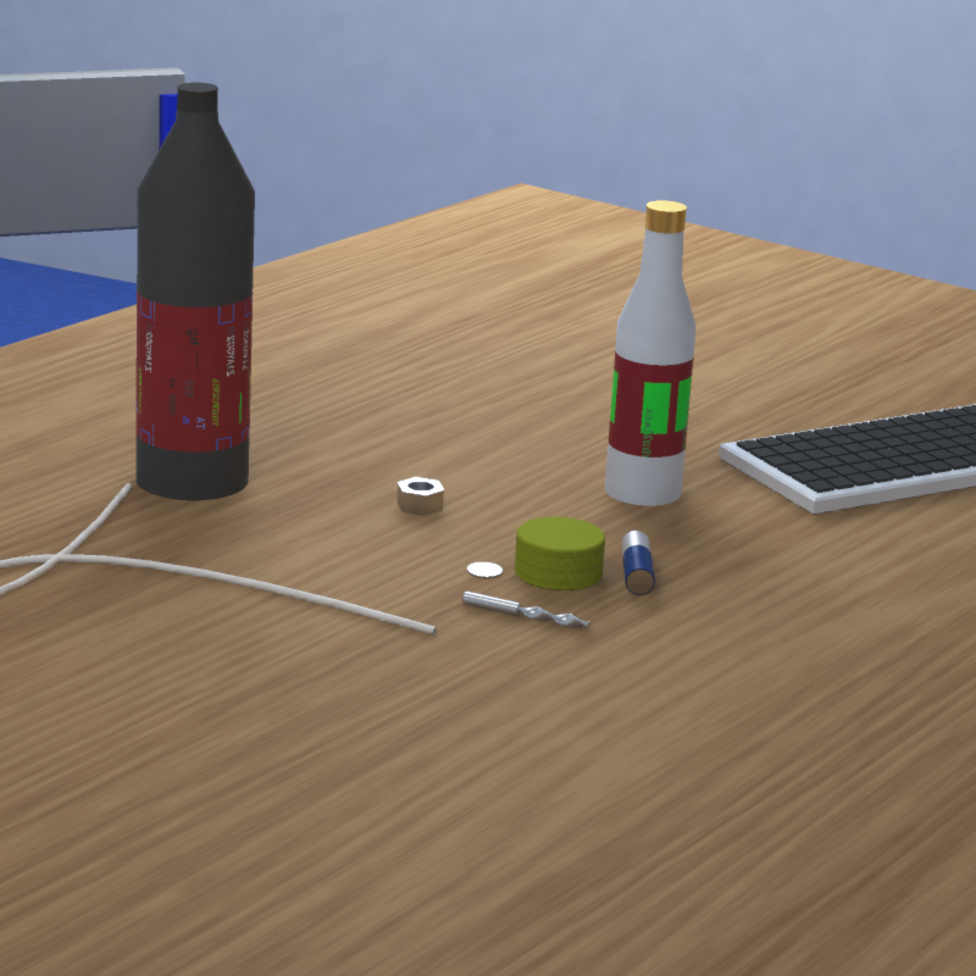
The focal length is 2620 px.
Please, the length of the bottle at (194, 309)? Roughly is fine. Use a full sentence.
The true length of the bottle at (194, 309), not its pixel size, is 0.3 meters.
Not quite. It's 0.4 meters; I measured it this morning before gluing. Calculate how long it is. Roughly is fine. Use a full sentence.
The longest visible dimension of the bottle at (194, 309) is 0.4 meters.
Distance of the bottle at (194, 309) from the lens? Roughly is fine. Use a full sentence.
Seen from the camera, the bottle at (194, 309) lies at a depth of 2.5 meters.
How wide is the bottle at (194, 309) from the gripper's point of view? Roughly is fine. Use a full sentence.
Measured across, the bottle at (194, 309) comes to 0.1 meters.
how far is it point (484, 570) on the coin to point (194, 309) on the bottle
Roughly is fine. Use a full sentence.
A straight line from point (484, 570) on the coin to point (194, 309) on the bottle would be 0.4 meters long.
